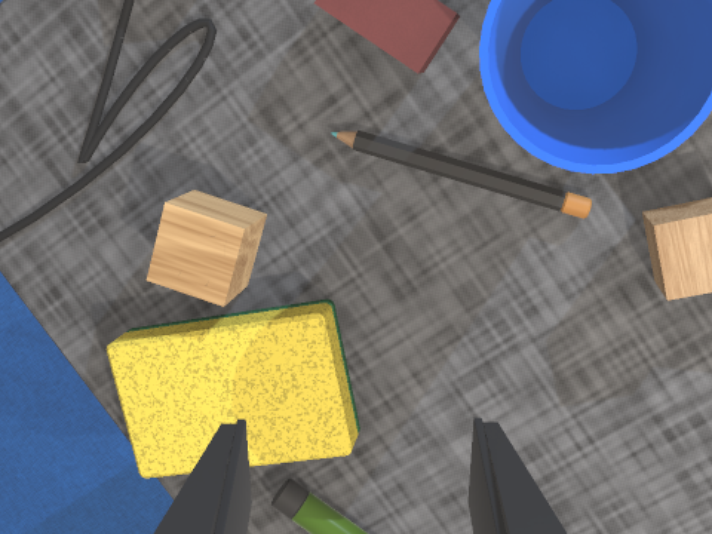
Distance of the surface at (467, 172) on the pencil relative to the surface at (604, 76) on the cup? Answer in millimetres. 73 mm
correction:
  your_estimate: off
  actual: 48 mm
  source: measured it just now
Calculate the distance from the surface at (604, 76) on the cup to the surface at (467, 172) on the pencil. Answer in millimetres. 48 mm
